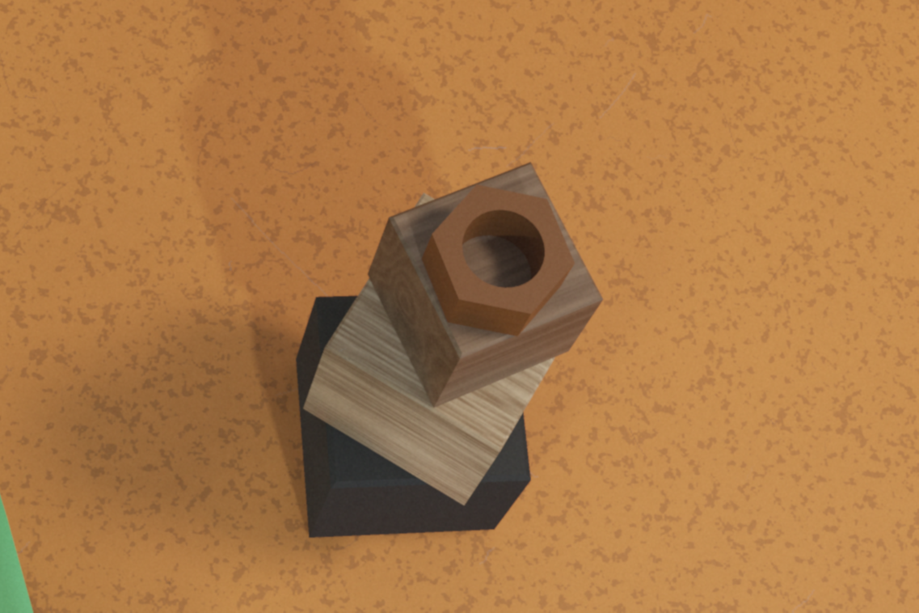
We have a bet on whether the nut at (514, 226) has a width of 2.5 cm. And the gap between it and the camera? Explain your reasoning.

Real span ≈ 3.2 cm
Edge pixels: (446, 318), (547, 200)
Apparent span = √((547 - 446)² + (318 - 200)²) = 155 px
Focal length ≈ 2160 px
Distance = focal length × real span / apparent span = 2160 × 3.2 / 155 = 44.6 cm
